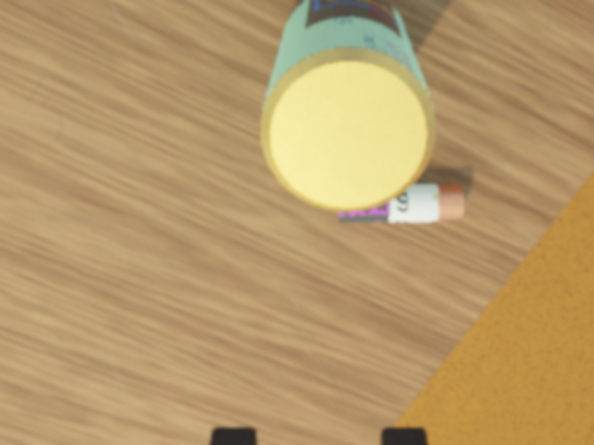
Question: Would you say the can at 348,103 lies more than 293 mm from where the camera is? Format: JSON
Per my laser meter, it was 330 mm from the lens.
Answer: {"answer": true}

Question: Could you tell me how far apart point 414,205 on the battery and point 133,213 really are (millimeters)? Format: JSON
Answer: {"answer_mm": 220}

